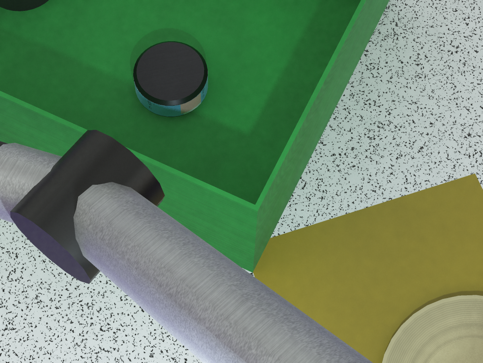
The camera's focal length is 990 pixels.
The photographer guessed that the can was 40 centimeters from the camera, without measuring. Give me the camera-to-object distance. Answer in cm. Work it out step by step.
Real size ≈ 8.4 cm
Edges: (133, 79), (207, 79)
Size in pixels = 207 - 133 = 74 px
Distance = focal length · real size / size in pixels = 990 · 8.4 / 74 = 112.4 cm
